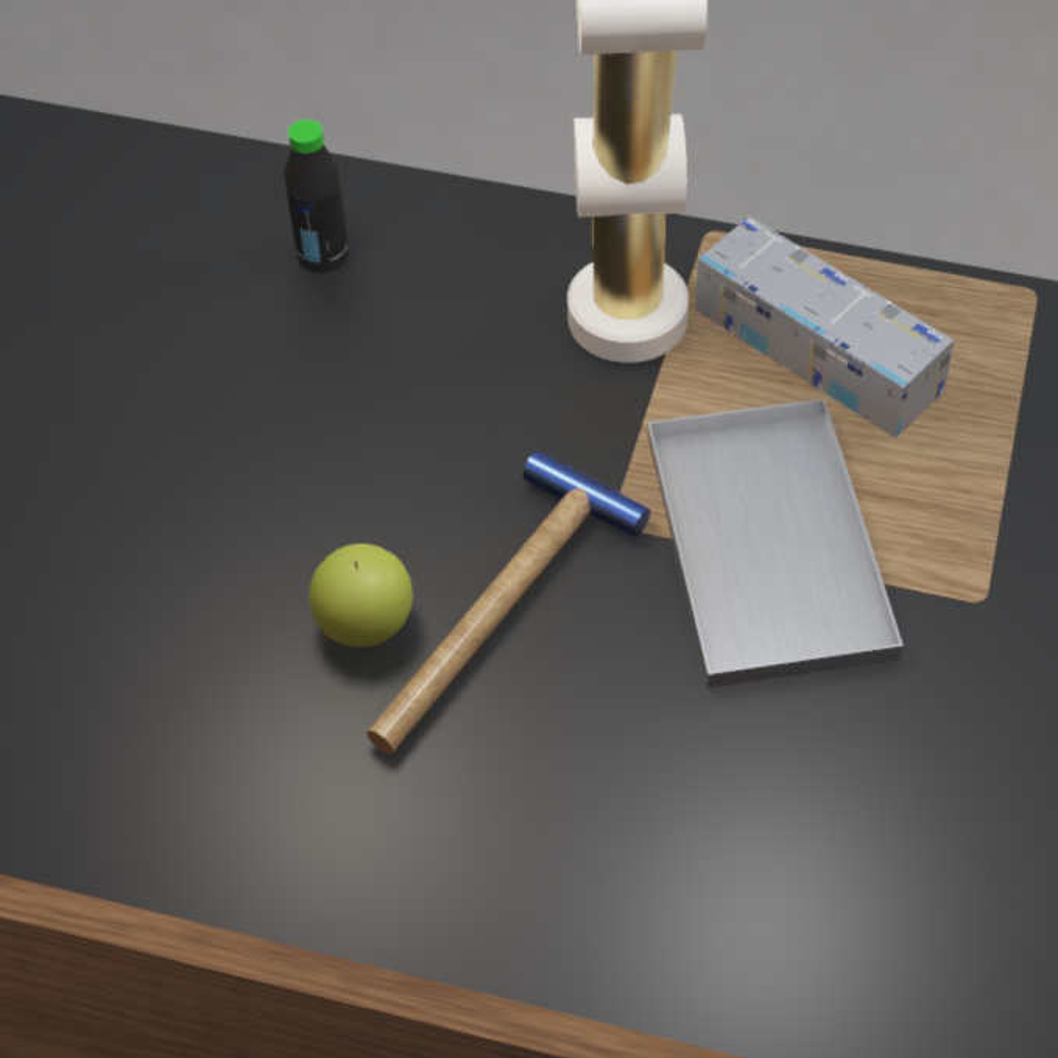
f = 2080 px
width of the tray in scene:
0.16 m
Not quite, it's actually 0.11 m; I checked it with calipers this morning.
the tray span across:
0.11 m
